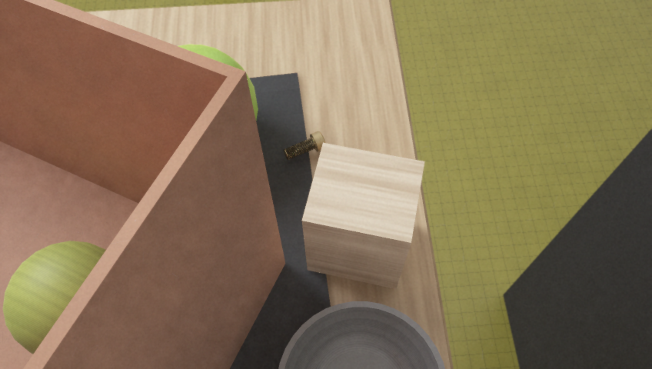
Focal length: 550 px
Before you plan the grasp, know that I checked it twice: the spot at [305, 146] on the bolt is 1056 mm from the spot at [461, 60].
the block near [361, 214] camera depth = 216 mm
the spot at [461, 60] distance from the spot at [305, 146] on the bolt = 1056 mm
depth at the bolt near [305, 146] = 289 mm
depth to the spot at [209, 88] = 151 mm
